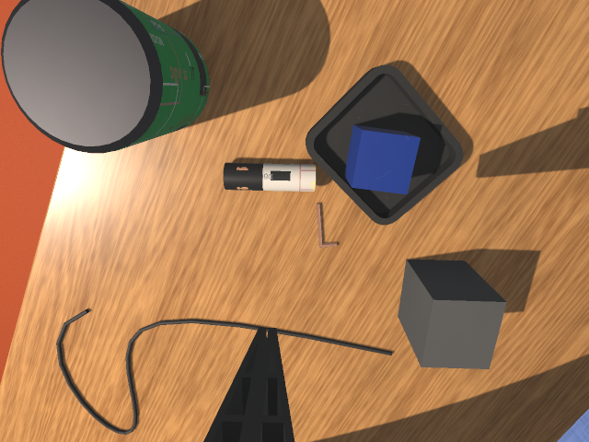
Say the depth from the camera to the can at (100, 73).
16.8 centimetres
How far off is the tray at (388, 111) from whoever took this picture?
27.6 centimetres
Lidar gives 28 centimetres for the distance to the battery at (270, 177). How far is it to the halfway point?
14 centimetres
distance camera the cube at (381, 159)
25.3 centimetres
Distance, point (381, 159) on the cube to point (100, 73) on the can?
17.4 centimetres
